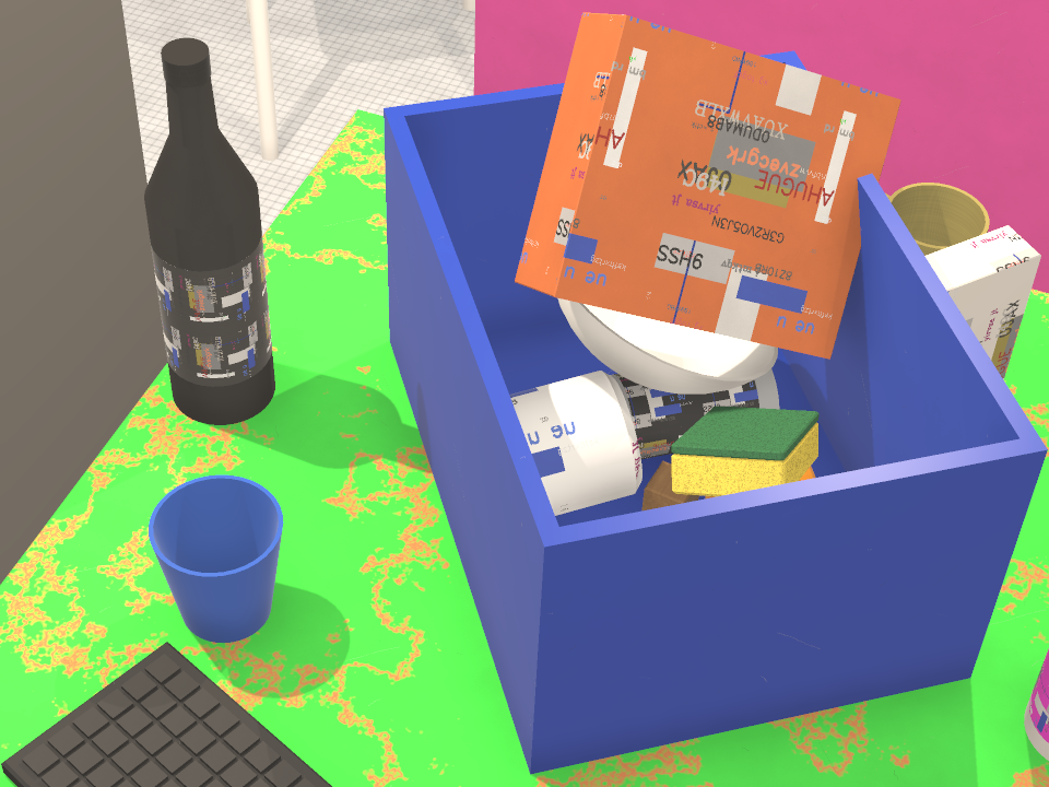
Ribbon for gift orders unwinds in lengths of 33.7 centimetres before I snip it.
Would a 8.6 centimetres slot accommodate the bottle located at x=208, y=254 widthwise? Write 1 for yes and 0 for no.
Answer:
1
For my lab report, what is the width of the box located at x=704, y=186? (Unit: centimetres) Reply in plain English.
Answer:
21.8 centimetres
